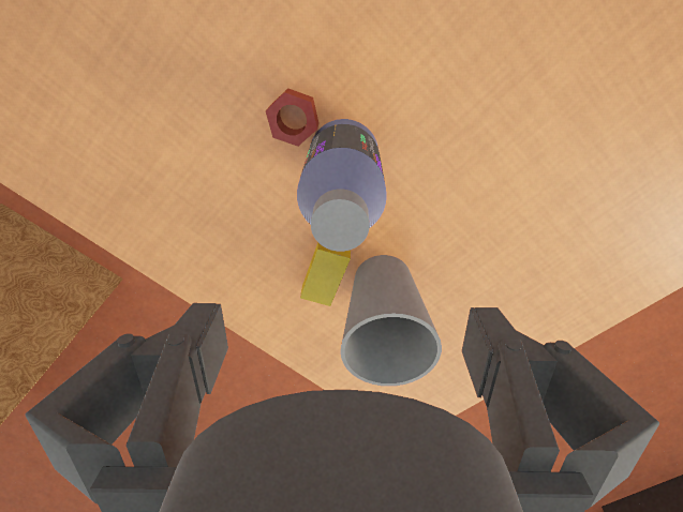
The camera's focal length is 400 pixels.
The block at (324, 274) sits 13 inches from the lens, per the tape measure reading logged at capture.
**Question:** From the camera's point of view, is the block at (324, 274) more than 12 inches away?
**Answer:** Yes.

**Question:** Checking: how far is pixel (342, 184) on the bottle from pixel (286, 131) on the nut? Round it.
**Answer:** 4 inches.

